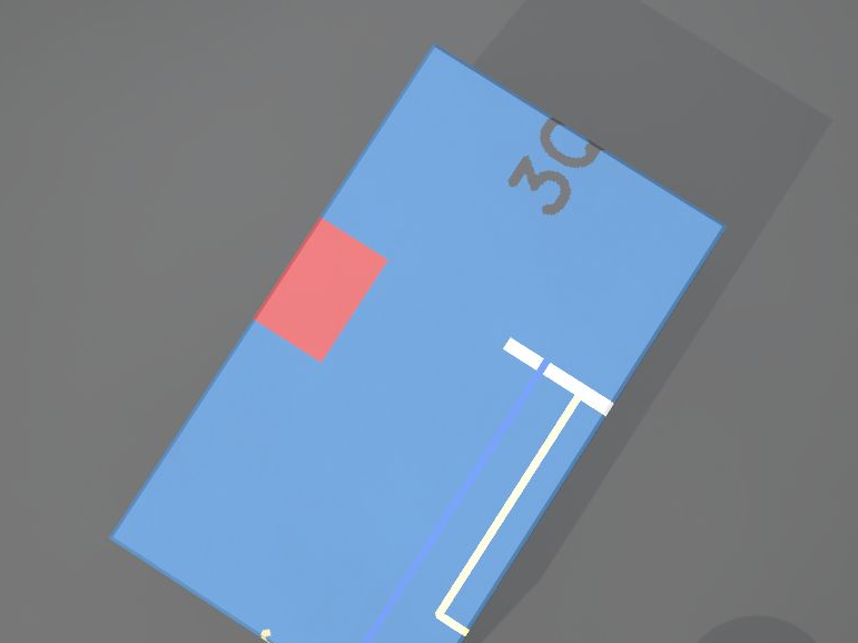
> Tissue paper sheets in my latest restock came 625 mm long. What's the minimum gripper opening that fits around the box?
Roughly 71 mm
